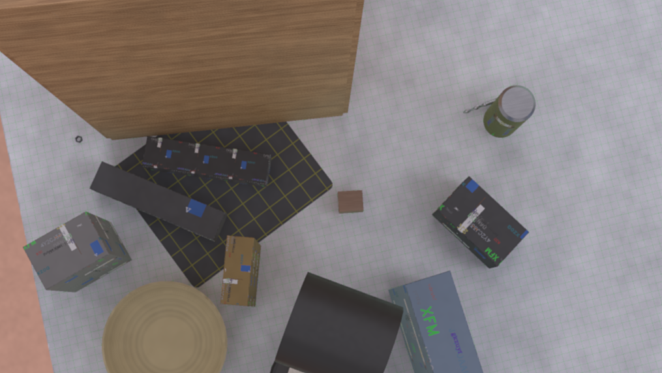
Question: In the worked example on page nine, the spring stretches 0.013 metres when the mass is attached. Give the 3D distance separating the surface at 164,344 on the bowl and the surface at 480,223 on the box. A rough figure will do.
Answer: Somewhere around 0.5 metres.

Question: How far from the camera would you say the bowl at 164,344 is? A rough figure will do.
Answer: That's 1.4 metres.

